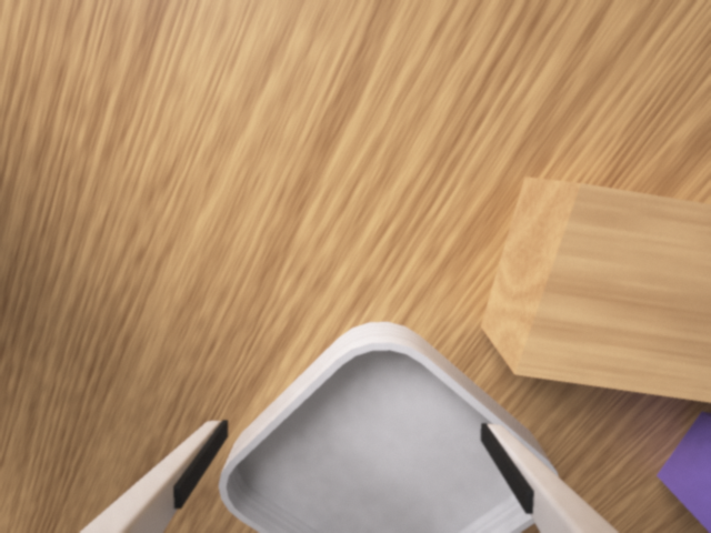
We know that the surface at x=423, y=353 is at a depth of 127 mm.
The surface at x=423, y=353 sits 127 mm from the camera.
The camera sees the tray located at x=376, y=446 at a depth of 155 mm.
